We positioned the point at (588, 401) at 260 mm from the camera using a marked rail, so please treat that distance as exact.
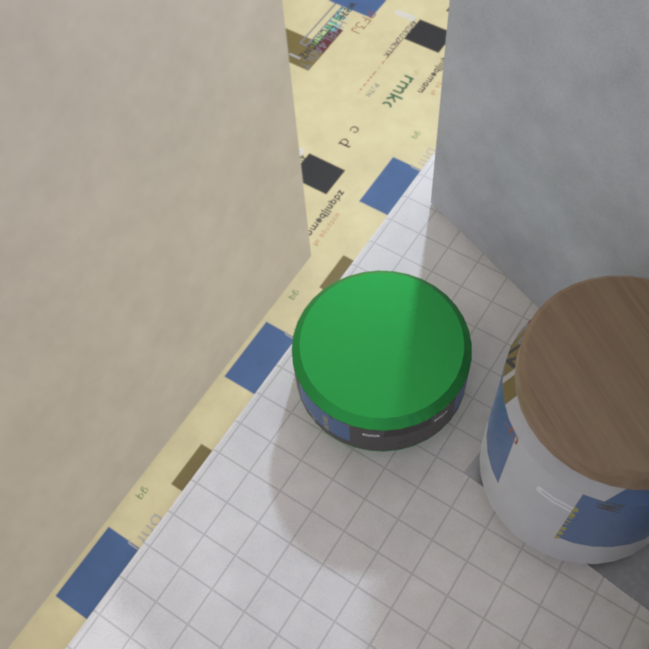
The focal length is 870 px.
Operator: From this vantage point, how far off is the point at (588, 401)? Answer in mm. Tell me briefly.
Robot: 260 mm.
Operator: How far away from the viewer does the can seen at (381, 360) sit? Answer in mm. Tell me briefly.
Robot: The depth is 341 mm.
